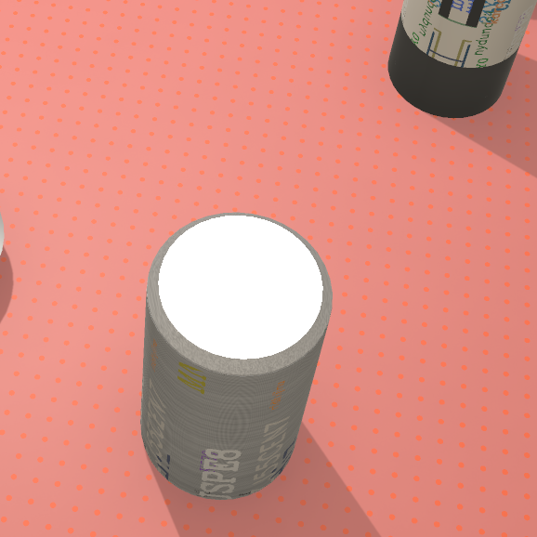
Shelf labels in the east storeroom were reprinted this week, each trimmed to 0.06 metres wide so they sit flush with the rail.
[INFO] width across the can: 0.063 metres.
